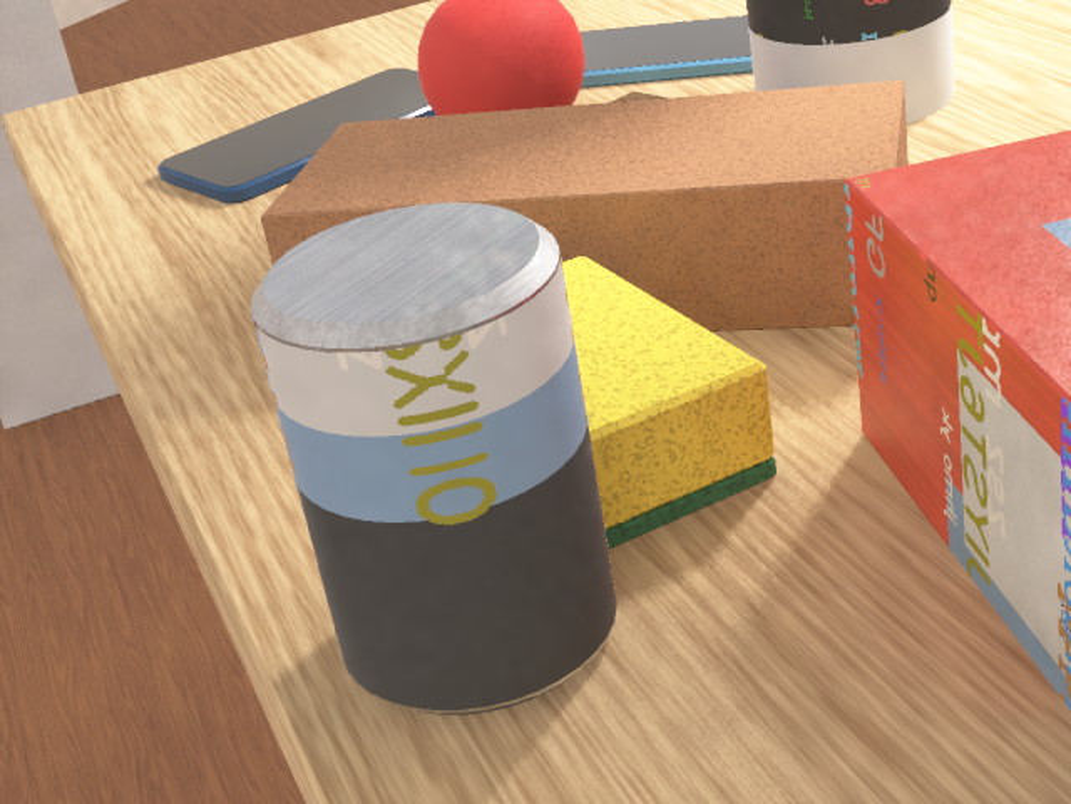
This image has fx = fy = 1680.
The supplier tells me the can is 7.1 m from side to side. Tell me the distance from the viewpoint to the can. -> Approximately 37.8 centimeters
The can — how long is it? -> Approximately 12.6 centimeters
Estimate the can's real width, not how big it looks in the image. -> It looks closer to 7.1 centimeters, so I'd double-check that 7.1 m.
